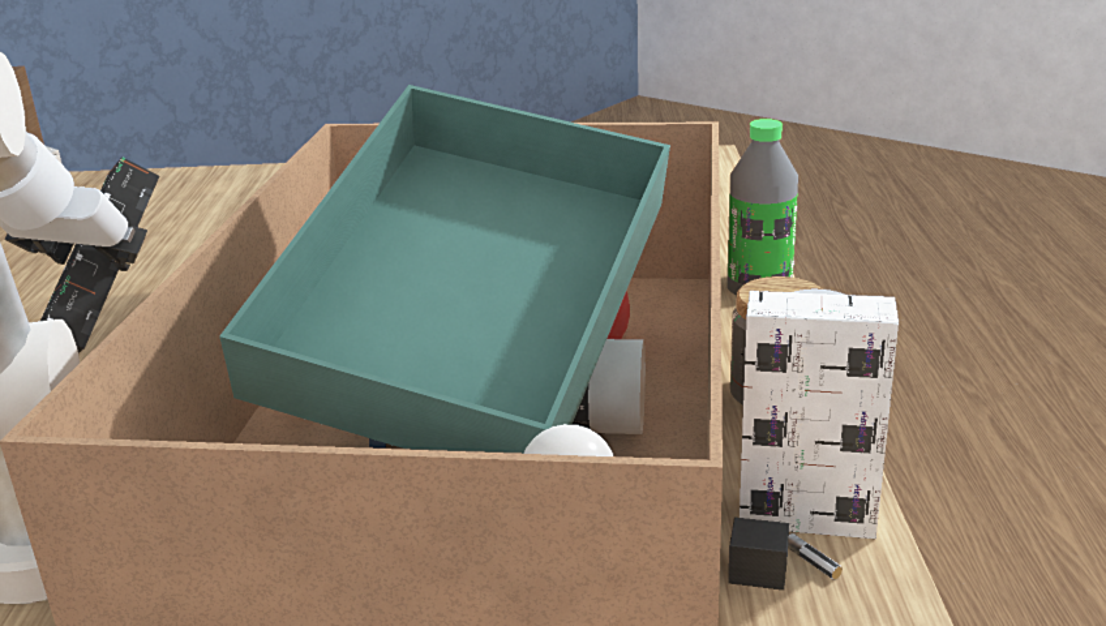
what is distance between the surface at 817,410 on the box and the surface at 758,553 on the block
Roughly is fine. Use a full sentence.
Taking depth into account, the surface at 817,410 on the box and the surface at 758,553 on the block are 10 centimeters apart.
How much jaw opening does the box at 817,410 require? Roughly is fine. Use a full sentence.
Width-wise, the box at 817,410 comes in at 9 centimeters.
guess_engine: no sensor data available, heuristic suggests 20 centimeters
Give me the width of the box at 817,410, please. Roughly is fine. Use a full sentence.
The box at 817,410 measures 9 centimeters across.
